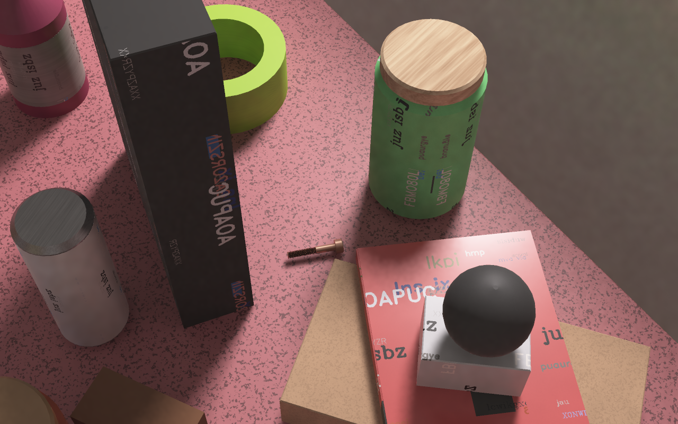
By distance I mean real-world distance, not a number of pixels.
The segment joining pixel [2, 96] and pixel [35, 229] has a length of 29.2 centimeters.
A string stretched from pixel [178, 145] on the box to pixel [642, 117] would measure 56.9 centimeters.
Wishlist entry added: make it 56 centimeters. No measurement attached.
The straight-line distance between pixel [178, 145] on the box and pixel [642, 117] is 56.9 centimeters.
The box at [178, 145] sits 51.5 centimeters from the camera.
